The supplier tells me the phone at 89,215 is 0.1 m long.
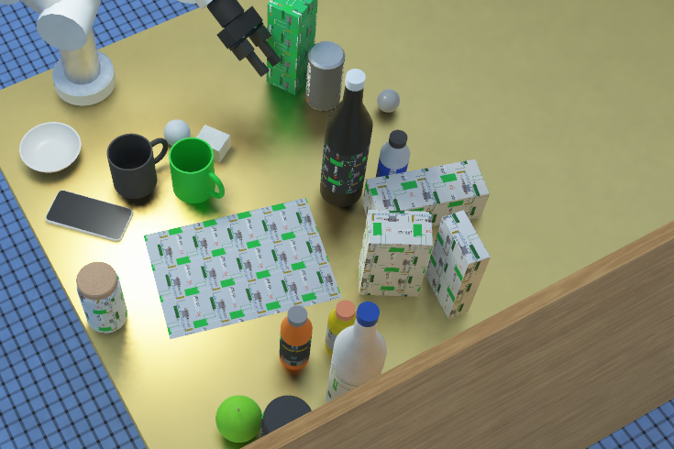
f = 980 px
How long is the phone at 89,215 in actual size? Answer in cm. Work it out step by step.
True size ≈ 10.0 cm, as given
So the length is 10.0 cm.
